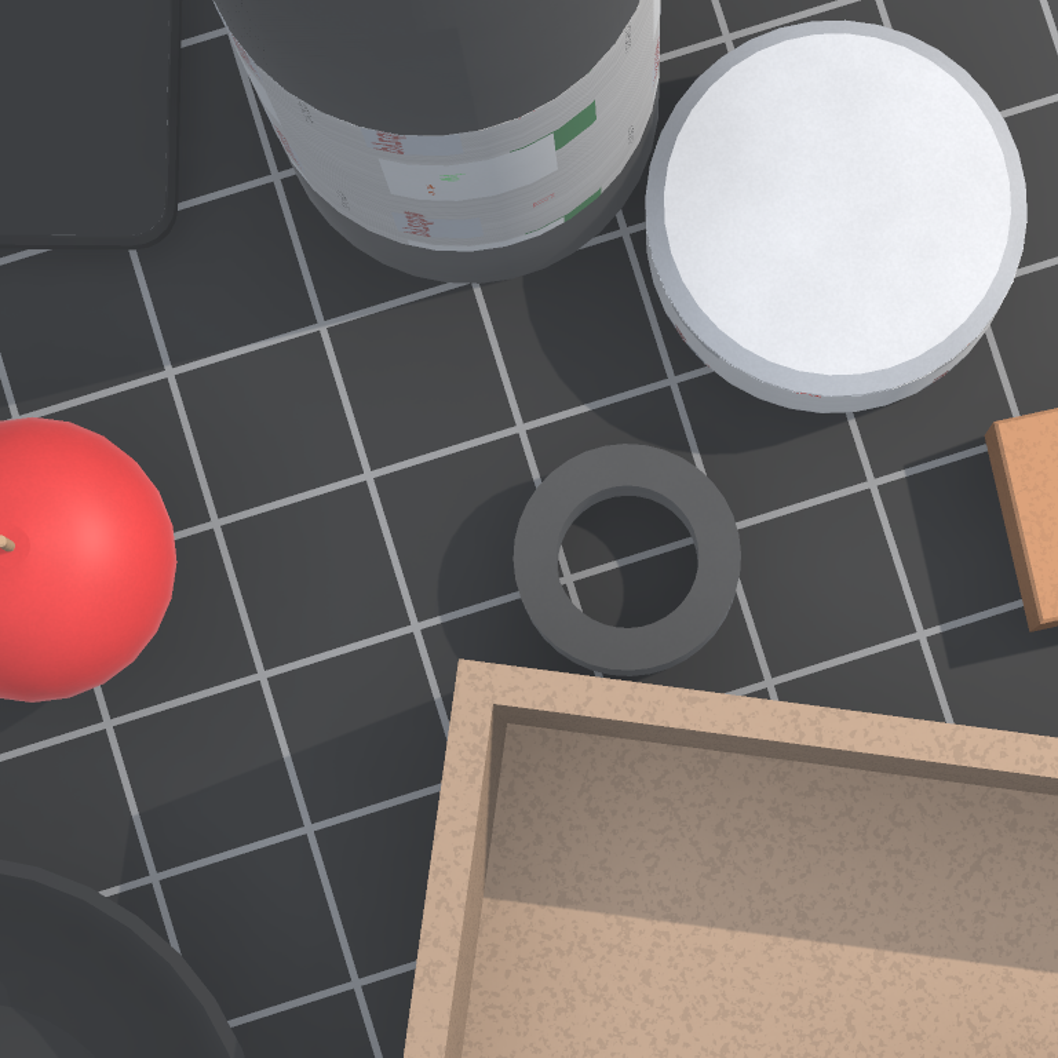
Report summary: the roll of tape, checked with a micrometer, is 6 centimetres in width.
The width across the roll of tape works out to 6 centimetres.
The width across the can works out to 10 centimetres.
